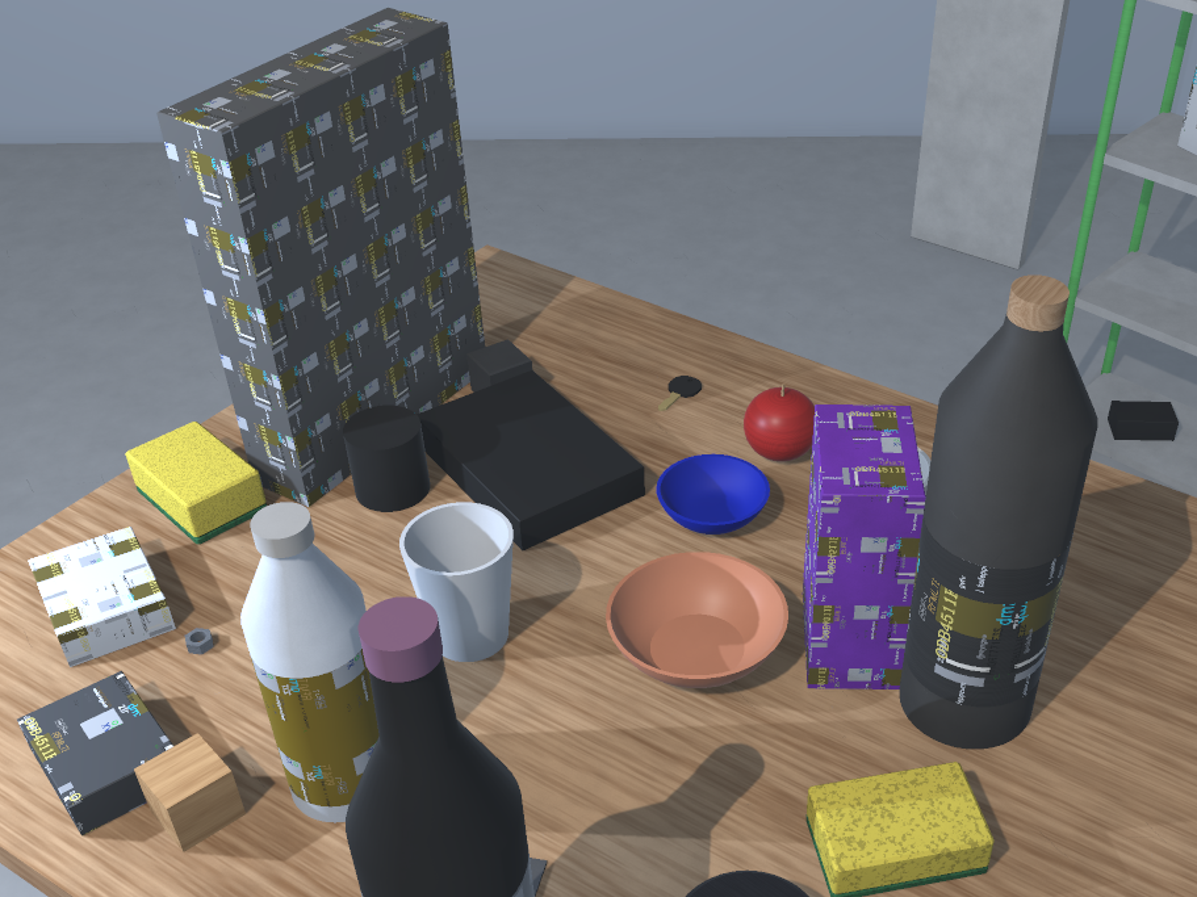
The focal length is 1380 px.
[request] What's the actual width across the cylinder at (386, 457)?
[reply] 55 millimeters
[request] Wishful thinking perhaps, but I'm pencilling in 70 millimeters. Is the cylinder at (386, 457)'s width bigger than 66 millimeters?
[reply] No
